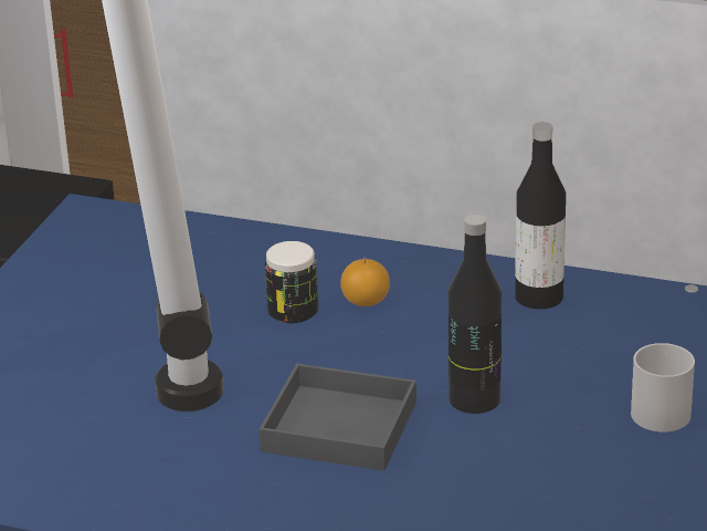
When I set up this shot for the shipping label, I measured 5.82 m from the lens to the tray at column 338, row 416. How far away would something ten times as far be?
58.2 m
